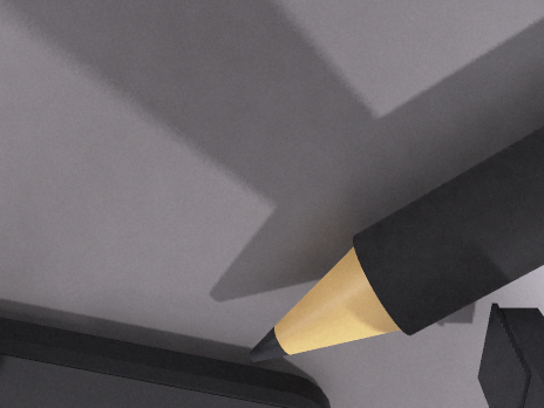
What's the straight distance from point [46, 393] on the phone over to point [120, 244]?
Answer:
2.8 centimetres.
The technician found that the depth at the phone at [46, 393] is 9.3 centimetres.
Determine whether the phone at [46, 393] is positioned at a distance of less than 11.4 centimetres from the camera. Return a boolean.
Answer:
True
